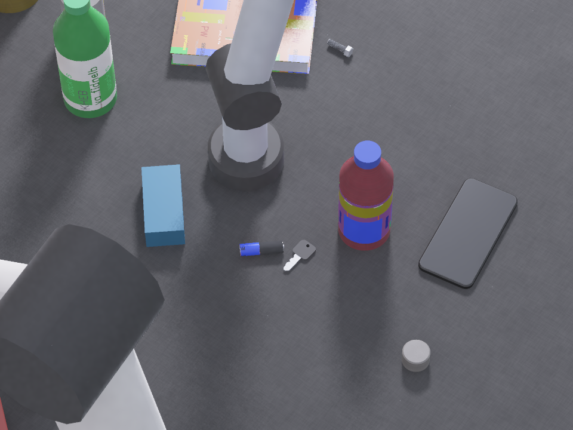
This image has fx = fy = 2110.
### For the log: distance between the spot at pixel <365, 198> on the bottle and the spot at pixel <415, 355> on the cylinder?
The straight-line distance between the spot at pixel <365, 198> on the bottle and the spot at pixel <415, 355> on the cylinder is 0.6 ft.

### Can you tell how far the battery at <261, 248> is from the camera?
The battery at <261, 248> is at a depth of 8 ft.

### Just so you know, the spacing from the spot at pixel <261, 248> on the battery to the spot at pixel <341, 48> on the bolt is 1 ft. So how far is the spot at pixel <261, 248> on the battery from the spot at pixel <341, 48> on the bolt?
Between the spot at pixel <261, 248> on the battery and the spot at pixel <341, 48> on the bolt, the distance is 1 ft.

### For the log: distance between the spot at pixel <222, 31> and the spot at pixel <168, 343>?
The 3D distance between the spot at pixel <222, 31> and the spot at pixel <168, 343> comes to 1.4 ft.

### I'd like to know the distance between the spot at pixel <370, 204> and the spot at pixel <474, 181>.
The spot at pixel <370, 204> and the spot at pixel <474, 181> are 0.6 ft apart.

